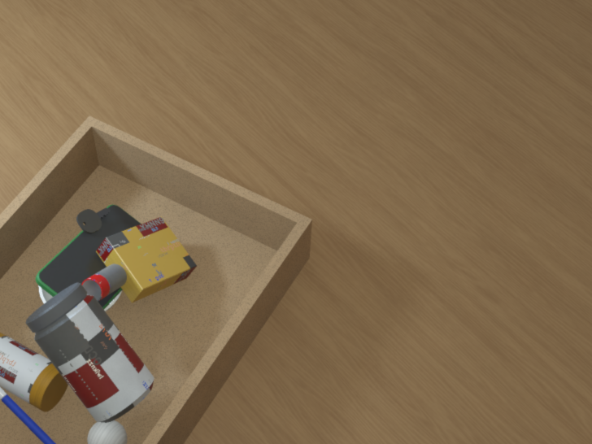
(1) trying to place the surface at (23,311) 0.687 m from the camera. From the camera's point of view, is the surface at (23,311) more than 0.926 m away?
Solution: yep
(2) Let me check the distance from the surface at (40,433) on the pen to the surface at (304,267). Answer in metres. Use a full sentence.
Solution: Taking depth into account, the surface at (40,433) on the pen and the surface at (304,267) are 0.353 m apart.
